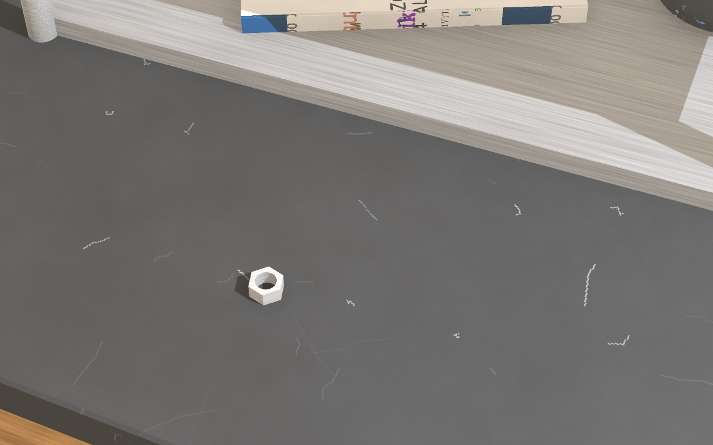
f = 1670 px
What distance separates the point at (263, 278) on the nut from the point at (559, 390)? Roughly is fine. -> About 16 centimetres
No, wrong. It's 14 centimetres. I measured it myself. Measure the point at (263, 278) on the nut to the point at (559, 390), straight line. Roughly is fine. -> 14 centimetres
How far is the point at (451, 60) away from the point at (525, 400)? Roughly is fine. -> About 19 centimetres
